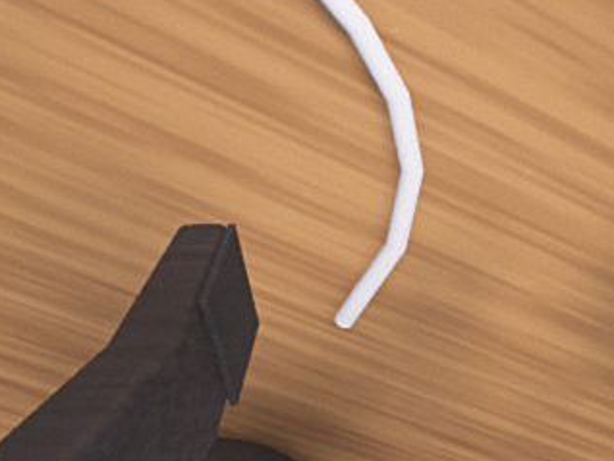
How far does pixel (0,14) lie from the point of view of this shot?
I'd estimate 18.5 centimetres.
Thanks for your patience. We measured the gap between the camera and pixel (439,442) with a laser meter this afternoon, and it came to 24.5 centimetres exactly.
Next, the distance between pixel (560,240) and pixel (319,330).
Straight line: 7.6 centimetres.
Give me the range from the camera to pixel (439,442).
The stated value is 24.5 centimetres.
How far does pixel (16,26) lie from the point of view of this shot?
The camera is 17.1 centimetres from pixel (16,26).
